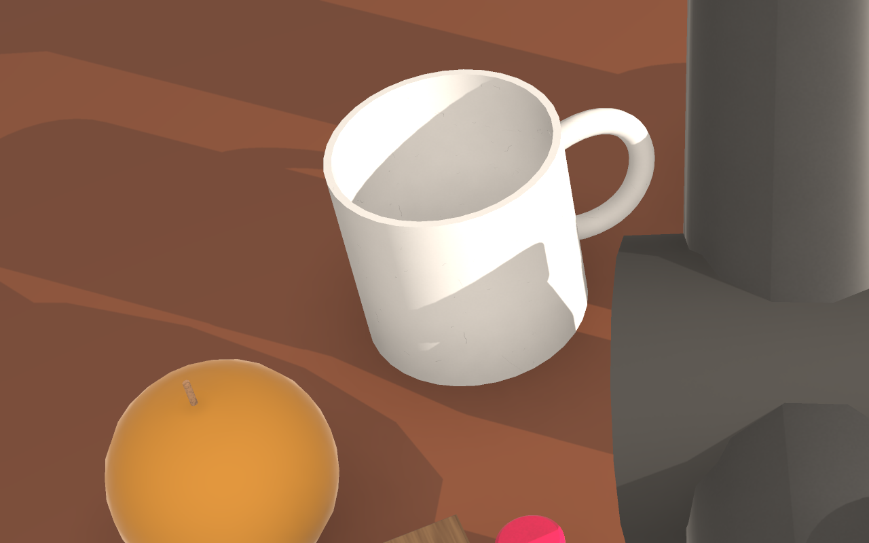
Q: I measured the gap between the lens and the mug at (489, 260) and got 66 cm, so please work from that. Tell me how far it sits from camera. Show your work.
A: Distance = 66.0 cm (given)
Answer: 66.0 cm
